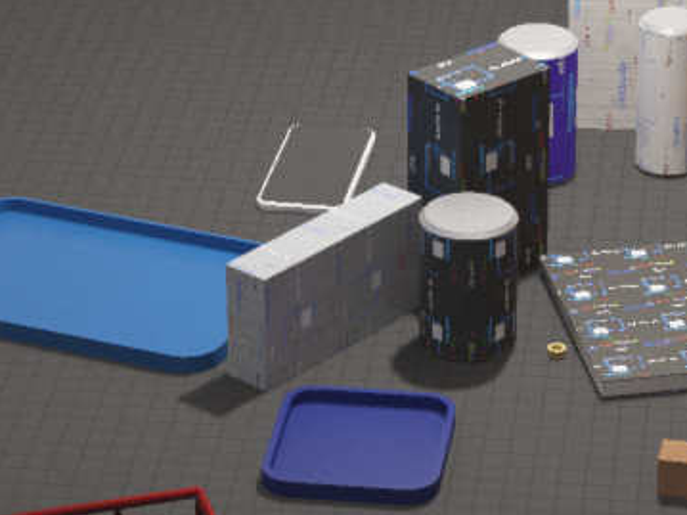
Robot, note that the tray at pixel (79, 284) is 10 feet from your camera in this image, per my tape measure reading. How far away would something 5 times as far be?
50 feet
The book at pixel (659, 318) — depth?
10 feet
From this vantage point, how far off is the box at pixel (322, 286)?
10 feet
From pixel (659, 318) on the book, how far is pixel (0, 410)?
2 feet
